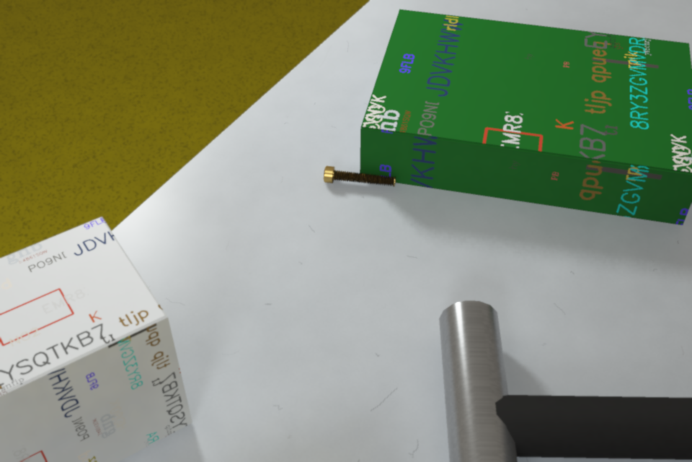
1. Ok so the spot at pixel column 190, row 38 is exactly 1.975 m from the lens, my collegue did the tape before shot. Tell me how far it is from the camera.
1.975 m
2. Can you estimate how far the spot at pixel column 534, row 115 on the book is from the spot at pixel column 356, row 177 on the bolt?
0.097 m
